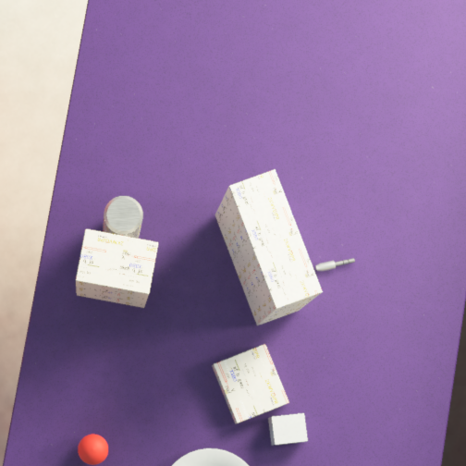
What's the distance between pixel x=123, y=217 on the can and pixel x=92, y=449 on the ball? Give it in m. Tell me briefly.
I'd say 0.33 meters.
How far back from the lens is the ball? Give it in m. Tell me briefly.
It's roughly 2.07 meters from the lens.
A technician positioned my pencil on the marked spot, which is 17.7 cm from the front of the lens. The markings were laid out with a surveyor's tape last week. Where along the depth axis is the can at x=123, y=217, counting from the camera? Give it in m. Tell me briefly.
The camera is 2.02 meters from the can at x=123, y=217.
